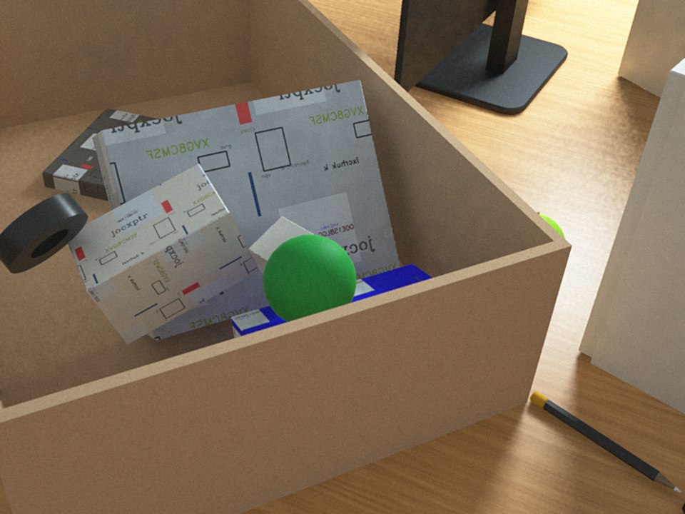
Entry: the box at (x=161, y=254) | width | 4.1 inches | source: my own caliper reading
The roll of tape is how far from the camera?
About 21 inches.
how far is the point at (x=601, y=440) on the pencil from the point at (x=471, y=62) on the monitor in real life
About 22.7 inches.
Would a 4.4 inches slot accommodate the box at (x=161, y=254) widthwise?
Yes.
